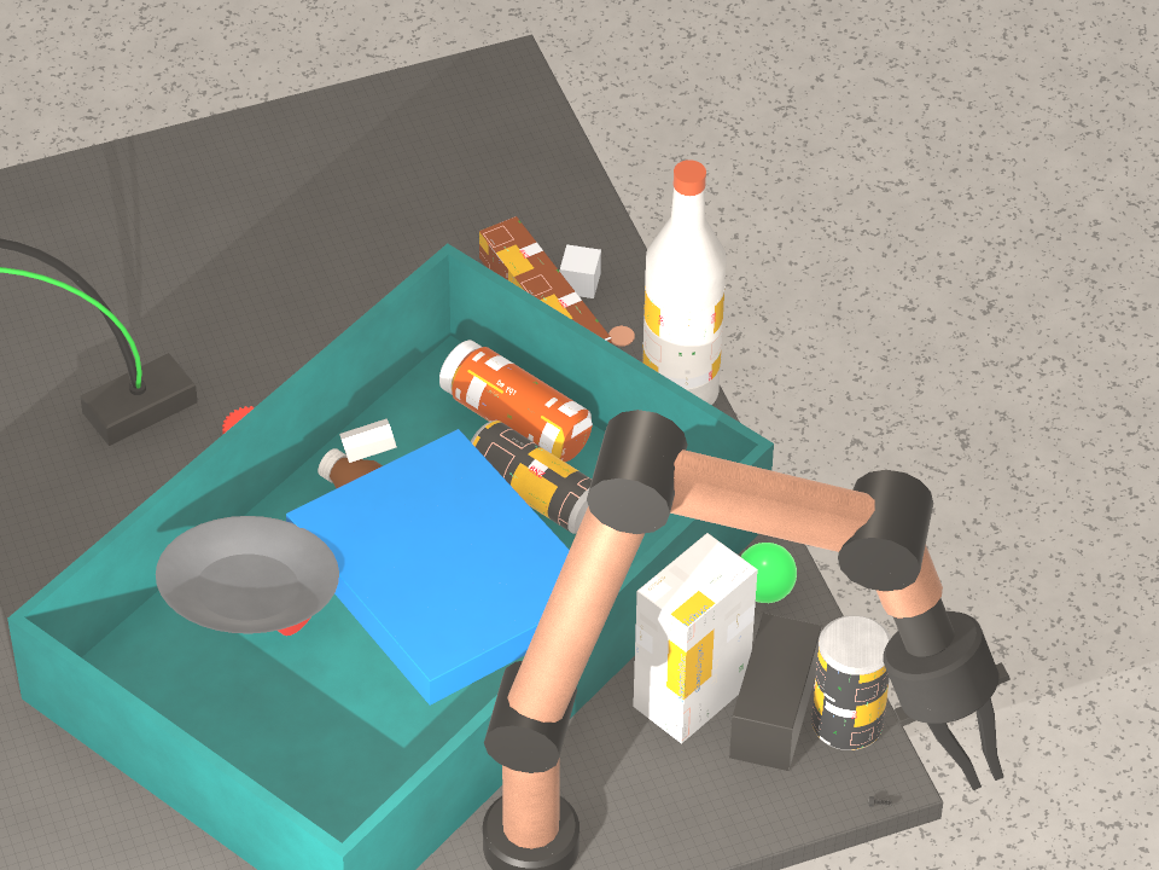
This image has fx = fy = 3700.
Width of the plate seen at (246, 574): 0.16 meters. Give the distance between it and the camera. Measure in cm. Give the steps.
Actual size: about 16.0 cm (your figure)
Edge pixels: (156, 574), (338, 574)
Size in the image = 338 - 156 = 182 px
Depth = focal length * actual size / size in the image = 3700 * 16.0 / 182 = 325.3 cm
